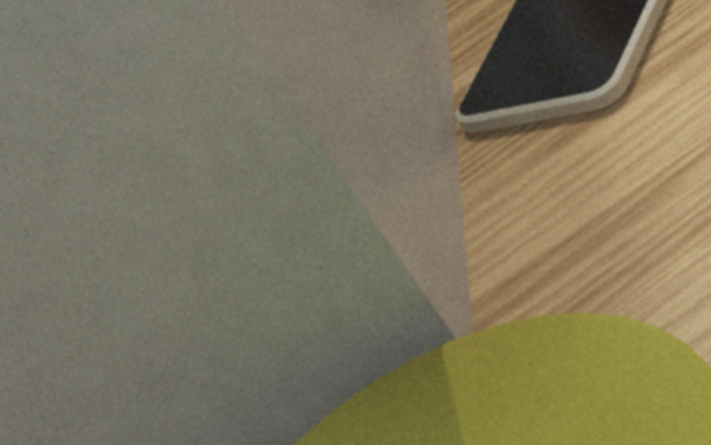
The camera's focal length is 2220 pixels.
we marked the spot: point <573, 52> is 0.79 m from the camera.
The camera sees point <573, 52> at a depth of 0.79 m.
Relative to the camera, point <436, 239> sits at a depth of 0.72 m.
